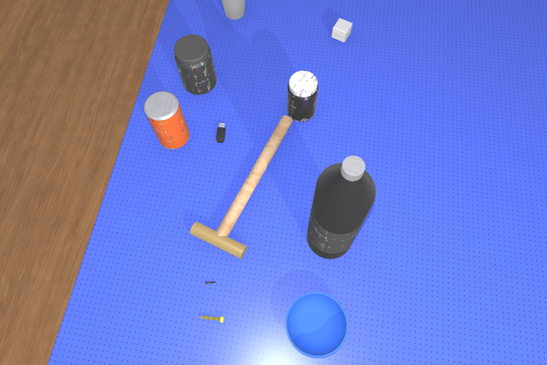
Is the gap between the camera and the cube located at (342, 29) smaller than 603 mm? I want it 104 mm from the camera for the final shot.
nope
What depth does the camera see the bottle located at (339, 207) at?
630 mm
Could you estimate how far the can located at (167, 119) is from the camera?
846 mm
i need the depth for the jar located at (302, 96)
887 mm
